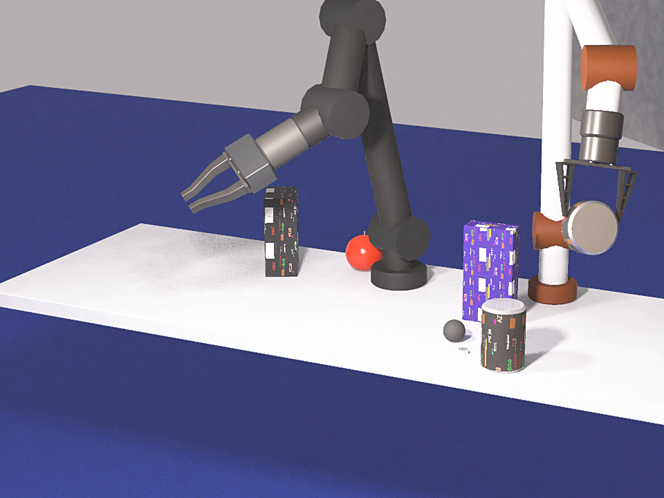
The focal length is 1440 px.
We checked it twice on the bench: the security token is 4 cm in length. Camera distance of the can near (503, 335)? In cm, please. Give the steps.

Physical size ≈ 12.3 cm
Edge pixels: (502, 373), (504, 298)
Apparent size = sqrt((504 - 502)^2 + (373 - 298)^2) = 75 px
Distance from the camera = focal length * physical size / apparent size = 1440 * 12.3 / 75 = 236.2 cm
